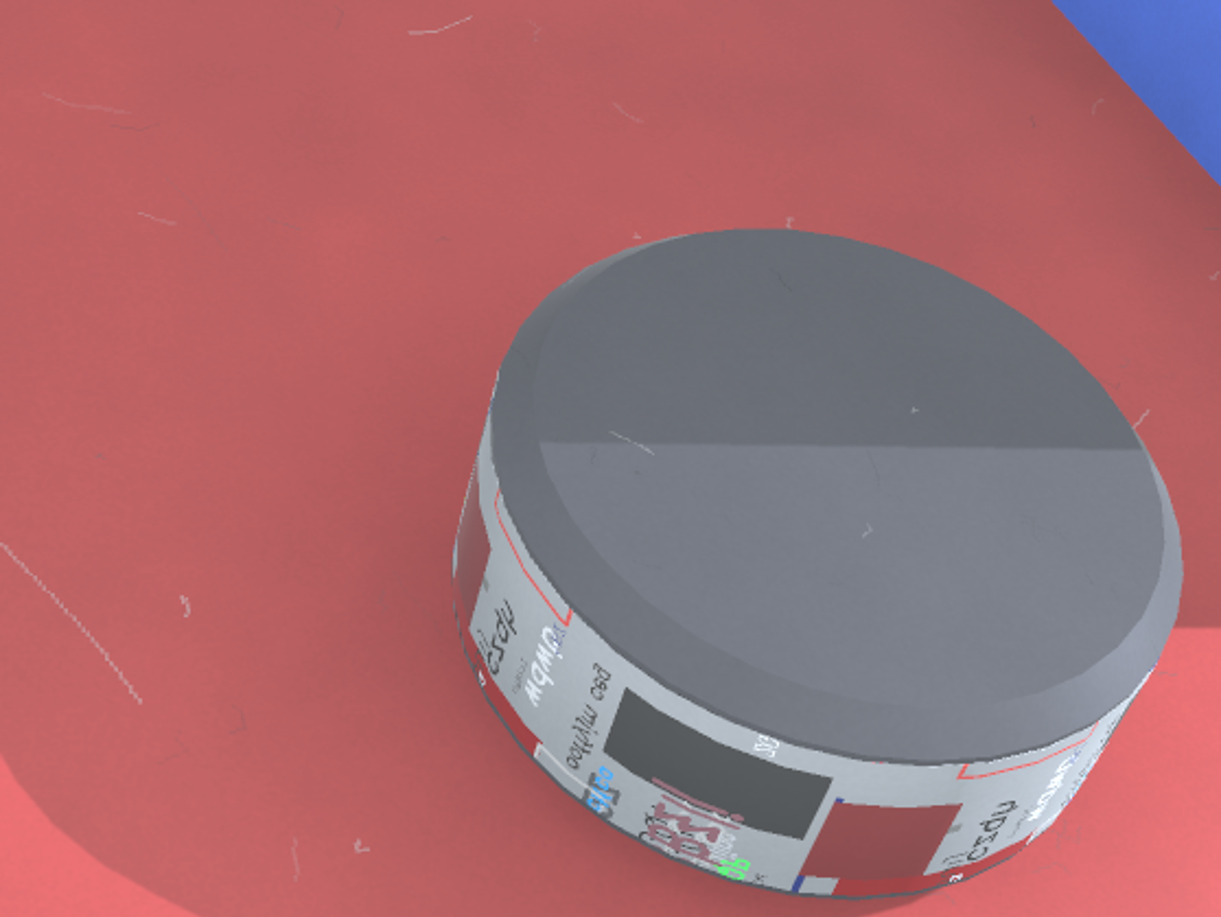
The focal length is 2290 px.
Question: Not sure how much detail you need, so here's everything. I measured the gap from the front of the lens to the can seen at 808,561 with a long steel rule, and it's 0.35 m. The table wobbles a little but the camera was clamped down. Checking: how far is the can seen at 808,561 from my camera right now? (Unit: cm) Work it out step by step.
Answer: Distance = 35.0 cm (as stated)
There's nothing to calculate: the depth is 35.0 cm.
